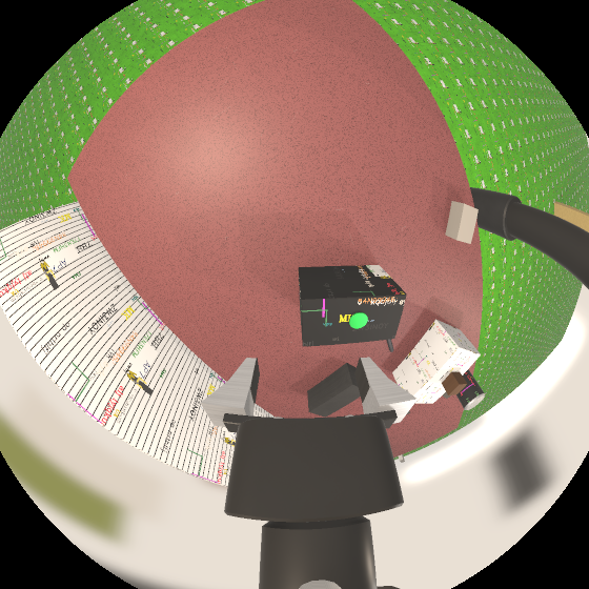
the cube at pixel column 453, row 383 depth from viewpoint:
0.278 metres
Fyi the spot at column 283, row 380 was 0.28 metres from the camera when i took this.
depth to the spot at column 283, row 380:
0.28 metres
